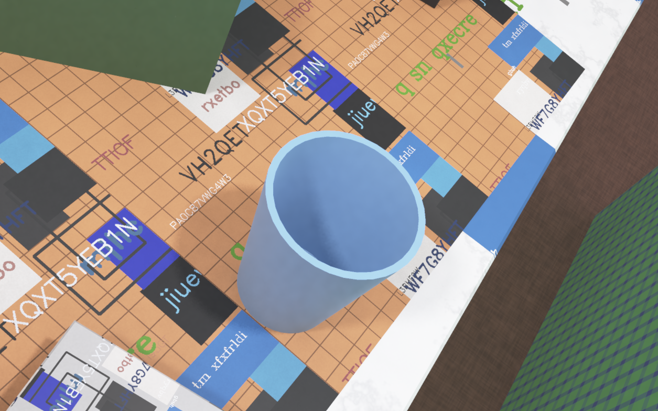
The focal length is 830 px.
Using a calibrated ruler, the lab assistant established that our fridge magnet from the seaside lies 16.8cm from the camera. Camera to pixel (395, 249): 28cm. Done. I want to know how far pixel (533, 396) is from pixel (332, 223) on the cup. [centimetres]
approximately 86.7 cm

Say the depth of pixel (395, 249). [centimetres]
28 cm

